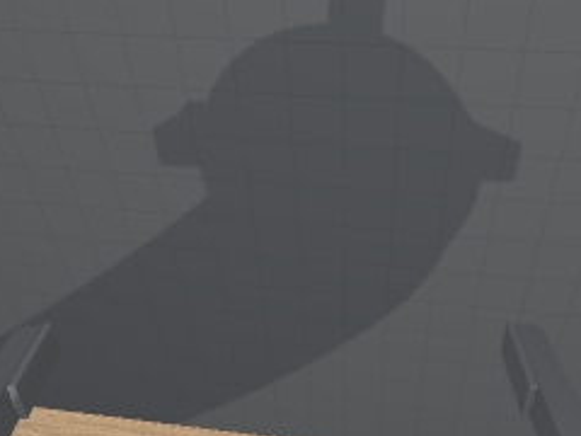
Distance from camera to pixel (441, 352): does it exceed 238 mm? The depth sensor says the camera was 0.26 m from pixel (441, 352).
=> yep
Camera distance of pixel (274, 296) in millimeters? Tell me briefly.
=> The range from the camera to pixel (274, 296) is 260 mm.
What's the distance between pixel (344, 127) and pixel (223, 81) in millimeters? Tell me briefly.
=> Measured point to point, pixel (344, 127) and pixel (223, 81) are 43 mm apart.
